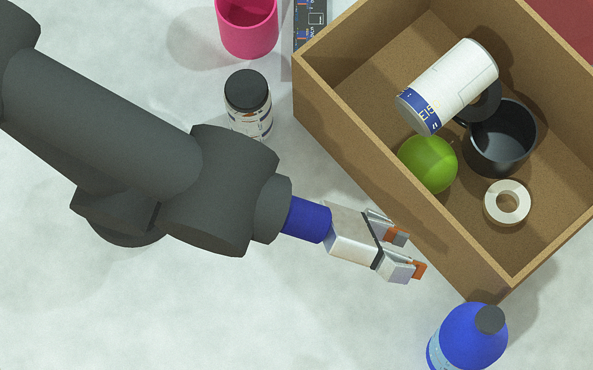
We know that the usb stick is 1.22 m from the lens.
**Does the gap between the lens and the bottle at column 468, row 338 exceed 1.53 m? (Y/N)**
N.

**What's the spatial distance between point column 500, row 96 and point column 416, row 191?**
Approx. 0.23 m.

